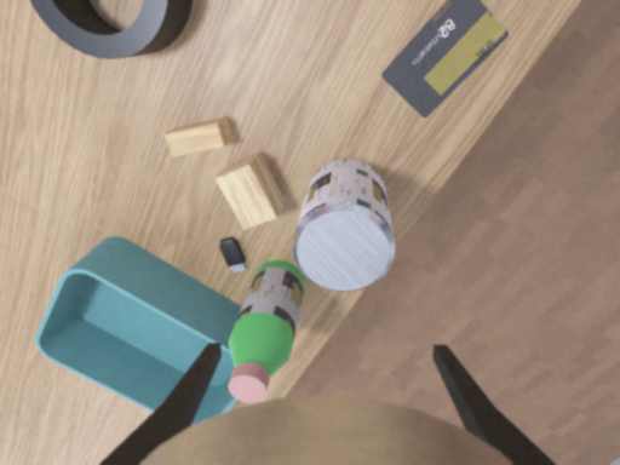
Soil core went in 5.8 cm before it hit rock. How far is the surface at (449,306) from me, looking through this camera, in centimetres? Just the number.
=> 123.5
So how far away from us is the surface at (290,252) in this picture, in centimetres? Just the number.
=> 41.9
